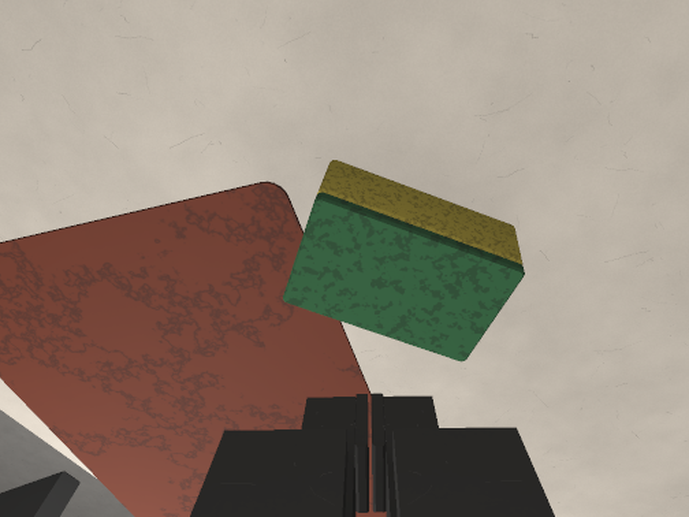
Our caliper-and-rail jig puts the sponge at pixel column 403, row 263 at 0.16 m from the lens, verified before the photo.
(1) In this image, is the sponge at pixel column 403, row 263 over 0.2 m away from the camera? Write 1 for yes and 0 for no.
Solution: 0
